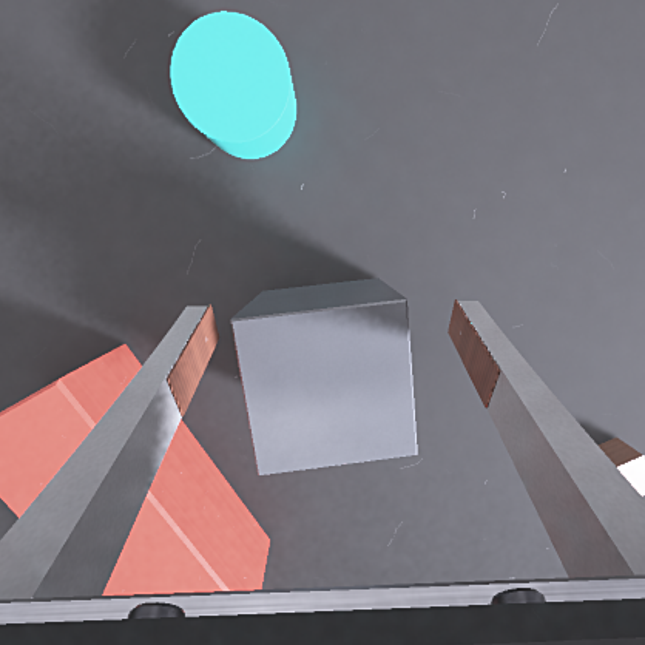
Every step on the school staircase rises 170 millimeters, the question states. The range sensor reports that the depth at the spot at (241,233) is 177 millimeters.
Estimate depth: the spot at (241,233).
The distance between the lens and the spot at (241,233) is 177 millimeters.
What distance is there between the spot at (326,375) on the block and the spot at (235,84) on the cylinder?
Straight-line distance, the spot at (326,375) on the block to the spot at (235,84) on the cylinder: 128 millimeters.
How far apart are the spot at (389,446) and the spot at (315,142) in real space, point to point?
Measured point to point, the spot at (389,446) and the spot at (315,142) are 152 millimeters apart.
